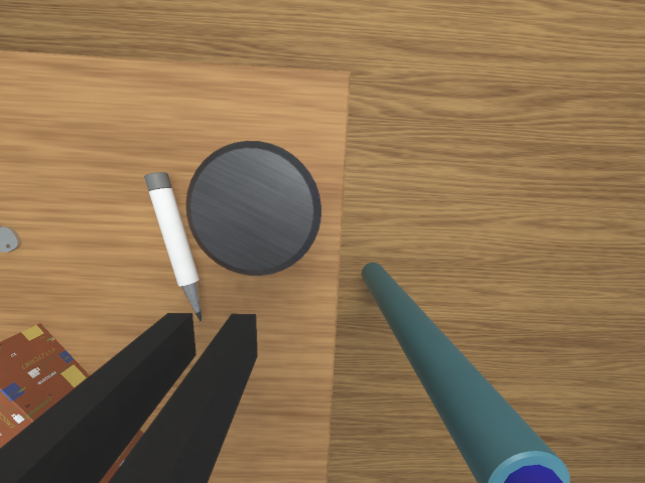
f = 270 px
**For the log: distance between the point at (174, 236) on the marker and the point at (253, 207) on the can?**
about 14.2 cm

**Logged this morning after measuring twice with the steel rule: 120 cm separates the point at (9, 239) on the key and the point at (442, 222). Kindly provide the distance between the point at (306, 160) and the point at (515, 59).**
about 124.9 cm

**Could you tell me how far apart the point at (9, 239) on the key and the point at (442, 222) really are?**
120 cm

